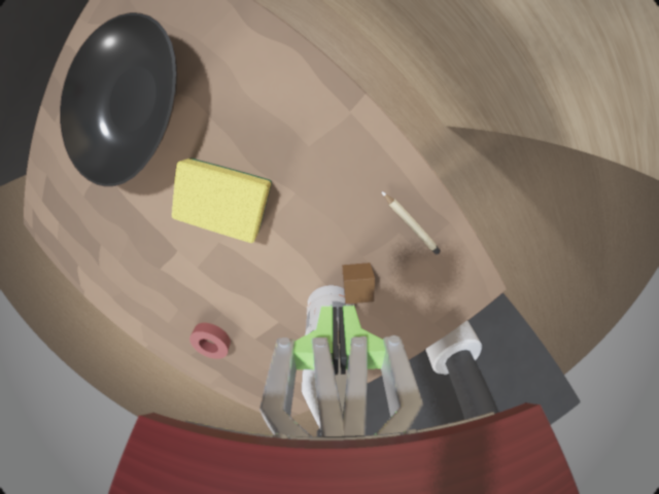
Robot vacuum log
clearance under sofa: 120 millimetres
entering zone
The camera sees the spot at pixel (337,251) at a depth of 276 millimetres.
